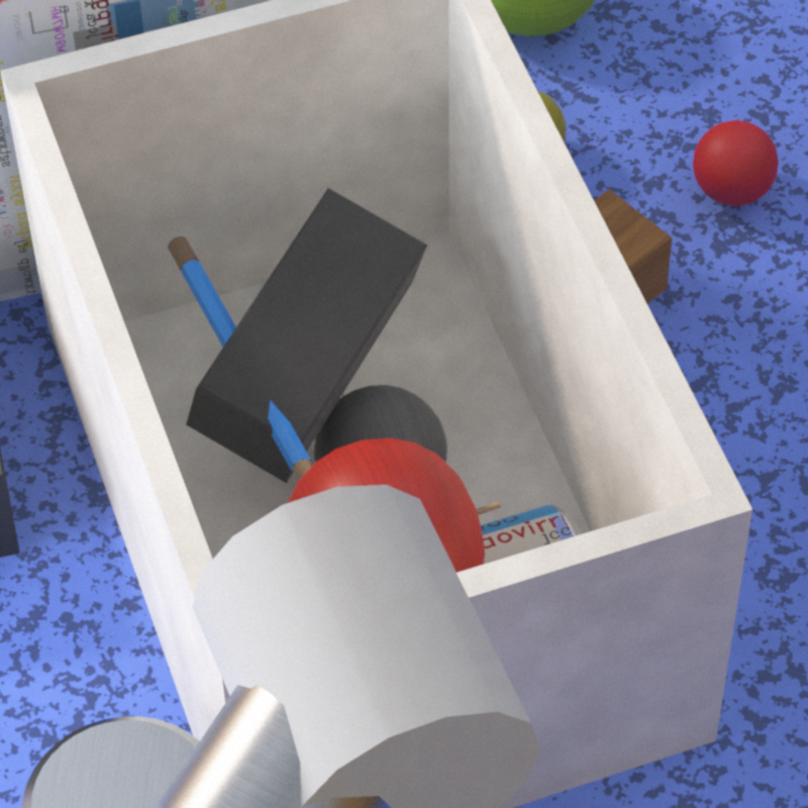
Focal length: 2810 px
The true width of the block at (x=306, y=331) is 51 mm.
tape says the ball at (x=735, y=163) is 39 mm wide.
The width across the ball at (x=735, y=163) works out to 39 mm.
